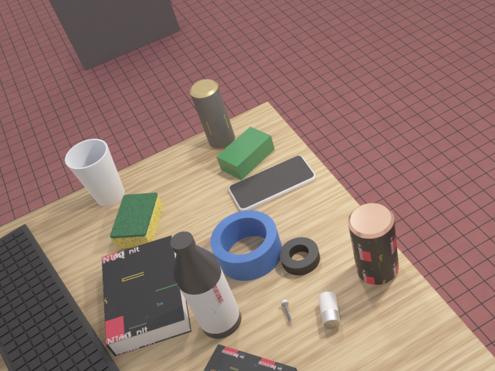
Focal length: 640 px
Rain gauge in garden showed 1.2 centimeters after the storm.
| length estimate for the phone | 14.8 centimeters. |
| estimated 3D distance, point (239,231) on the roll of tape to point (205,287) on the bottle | 21.6 centimeters. |
